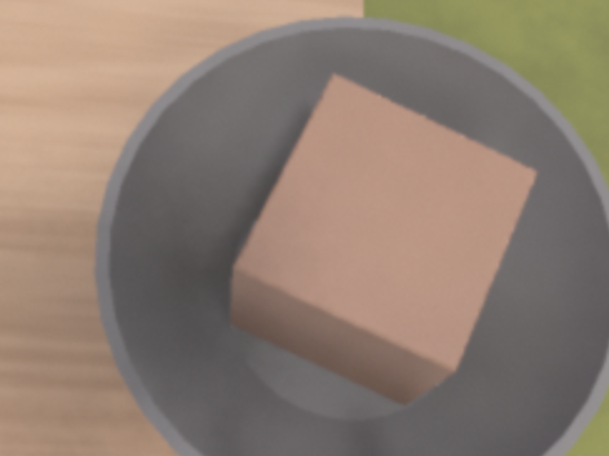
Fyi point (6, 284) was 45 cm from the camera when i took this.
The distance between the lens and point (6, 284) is 45 cm.
